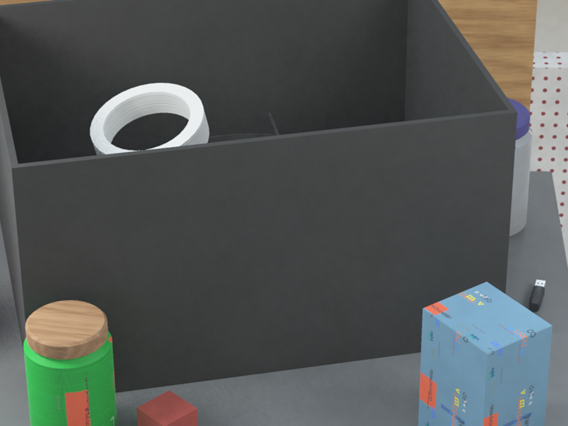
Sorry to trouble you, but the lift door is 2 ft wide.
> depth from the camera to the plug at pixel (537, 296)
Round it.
5 ft
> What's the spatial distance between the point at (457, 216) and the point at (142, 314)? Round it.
1 ft
